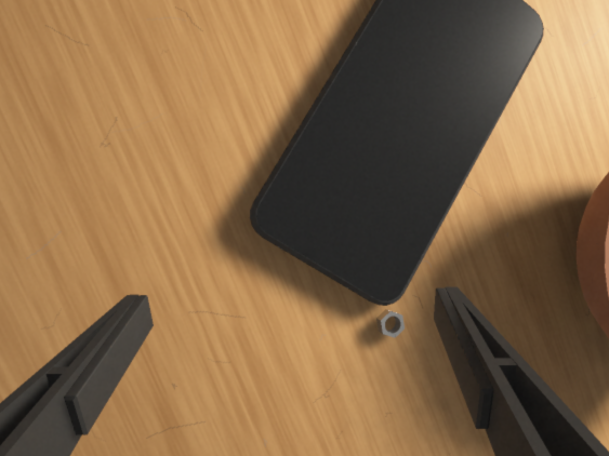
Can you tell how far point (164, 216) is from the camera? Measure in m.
0.17 metres
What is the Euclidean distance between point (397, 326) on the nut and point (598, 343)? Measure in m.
0.105 metres
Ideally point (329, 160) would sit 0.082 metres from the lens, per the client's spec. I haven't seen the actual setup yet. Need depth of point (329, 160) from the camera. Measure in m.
0.176 metres
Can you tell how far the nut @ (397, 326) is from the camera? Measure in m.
0.188 metres
